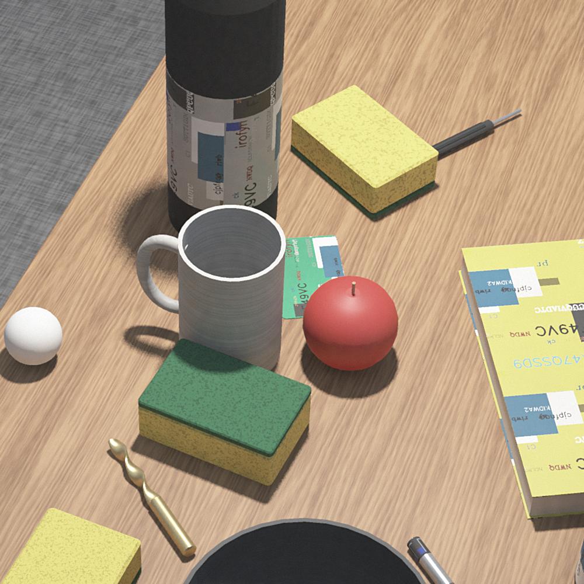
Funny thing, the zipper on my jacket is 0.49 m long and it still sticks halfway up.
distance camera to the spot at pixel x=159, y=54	2.72 m
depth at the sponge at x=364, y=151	1.49 m
